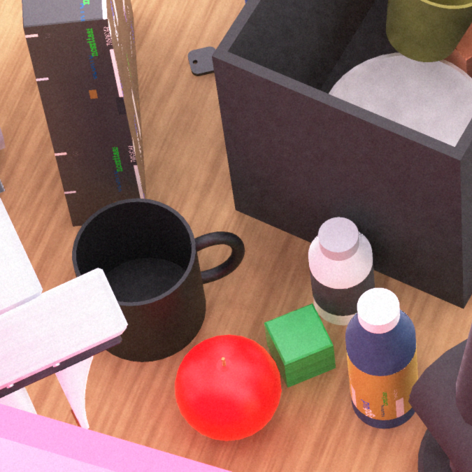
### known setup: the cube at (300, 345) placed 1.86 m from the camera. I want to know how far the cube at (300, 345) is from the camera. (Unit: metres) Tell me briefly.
It's 1.86 m, as stated.

